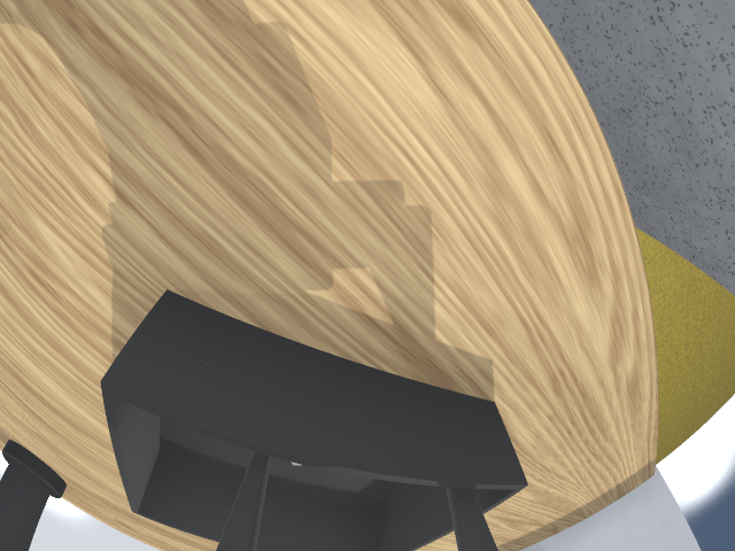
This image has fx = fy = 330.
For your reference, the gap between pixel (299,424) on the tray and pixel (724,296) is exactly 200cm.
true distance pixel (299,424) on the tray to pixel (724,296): 200cm
